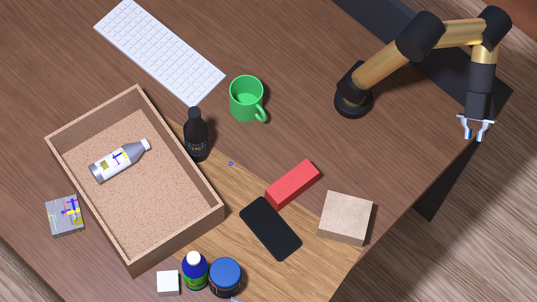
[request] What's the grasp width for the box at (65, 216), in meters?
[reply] Approximately 0.08 metres.
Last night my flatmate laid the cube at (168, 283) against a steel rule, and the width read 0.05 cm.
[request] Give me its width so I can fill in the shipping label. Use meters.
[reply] About 0.05 metres, going by the photo. Is 0.05 cm a typo?
